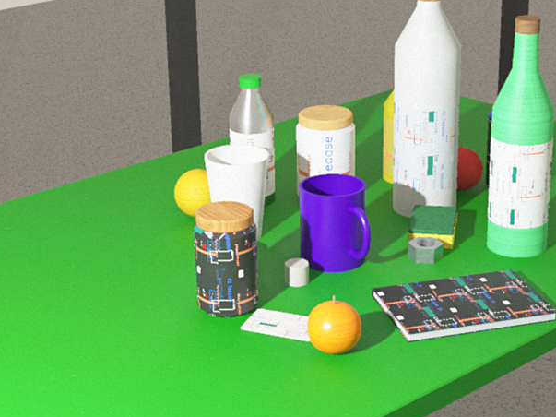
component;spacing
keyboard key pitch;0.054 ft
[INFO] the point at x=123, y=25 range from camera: 19 ft
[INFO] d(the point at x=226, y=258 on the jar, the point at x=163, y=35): 14 ft
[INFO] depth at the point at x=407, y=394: 4 ft
